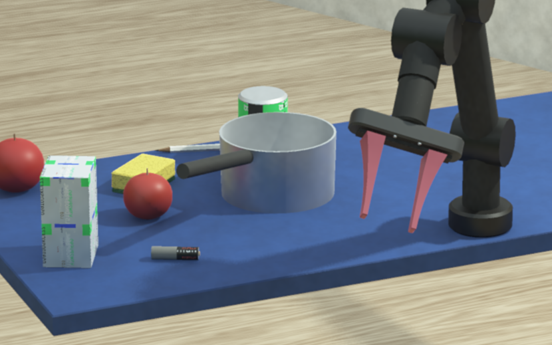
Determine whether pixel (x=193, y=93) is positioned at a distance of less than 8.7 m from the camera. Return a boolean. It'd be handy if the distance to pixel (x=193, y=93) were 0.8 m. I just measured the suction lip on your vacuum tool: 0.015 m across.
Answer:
true
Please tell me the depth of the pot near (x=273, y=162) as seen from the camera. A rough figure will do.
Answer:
4.1 m
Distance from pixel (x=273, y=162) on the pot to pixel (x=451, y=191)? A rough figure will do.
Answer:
0.3 m
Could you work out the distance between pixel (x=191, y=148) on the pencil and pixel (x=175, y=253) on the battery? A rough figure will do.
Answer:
0.4 m
